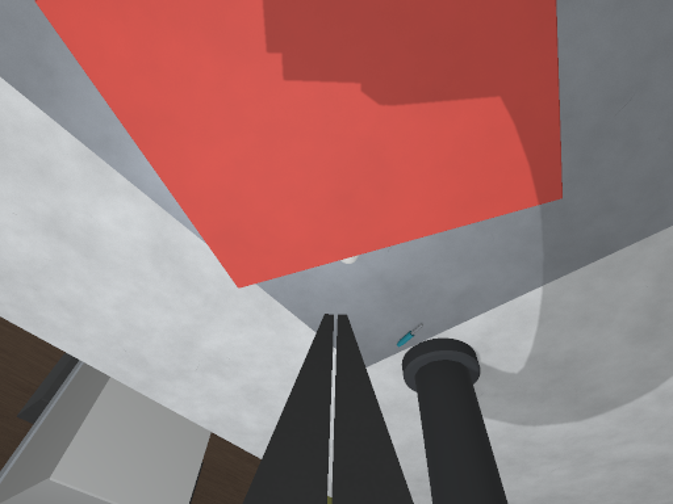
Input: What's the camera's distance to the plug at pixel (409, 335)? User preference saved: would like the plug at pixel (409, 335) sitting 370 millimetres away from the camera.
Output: About 422 millimetres
